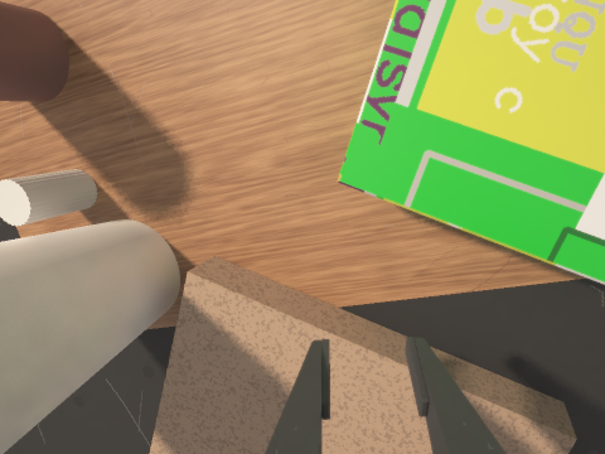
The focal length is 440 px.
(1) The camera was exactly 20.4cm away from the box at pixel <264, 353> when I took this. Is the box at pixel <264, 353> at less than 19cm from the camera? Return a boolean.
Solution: false
